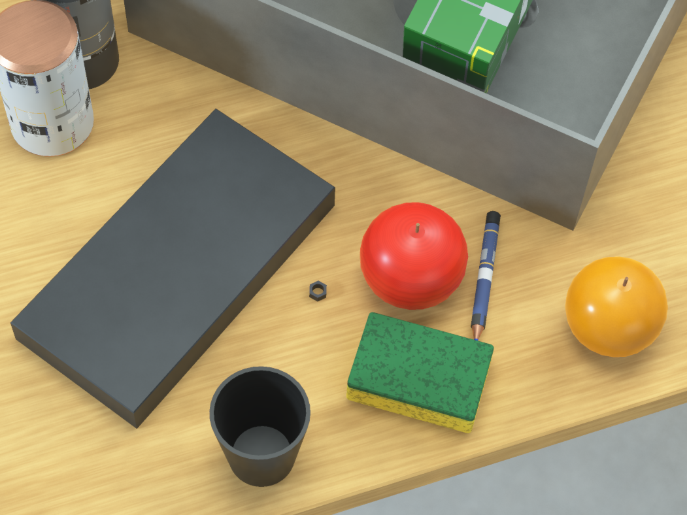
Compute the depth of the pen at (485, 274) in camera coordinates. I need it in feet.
4.2 feet
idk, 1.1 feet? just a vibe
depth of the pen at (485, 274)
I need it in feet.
4.2 feet
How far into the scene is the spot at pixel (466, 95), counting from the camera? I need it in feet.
4 feet
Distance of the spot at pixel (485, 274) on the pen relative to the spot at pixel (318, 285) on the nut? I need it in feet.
0.4 feet
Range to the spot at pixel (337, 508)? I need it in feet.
4 feet
